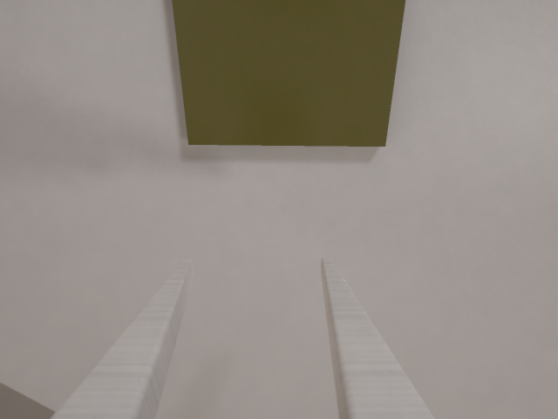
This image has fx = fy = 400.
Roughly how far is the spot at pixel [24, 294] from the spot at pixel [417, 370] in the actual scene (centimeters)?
25.1 cm
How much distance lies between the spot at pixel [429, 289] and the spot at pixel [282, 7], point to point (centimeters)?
16.9 cm
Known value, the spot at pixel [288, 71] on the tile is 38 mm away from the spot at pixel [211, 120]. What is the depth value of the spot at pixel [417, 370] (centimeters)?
25.1 cm
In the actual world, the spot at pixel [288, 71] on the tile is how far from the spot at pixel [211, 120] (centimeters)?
3.8 cm
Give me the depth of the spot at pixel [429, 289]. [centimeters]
21.9 cm
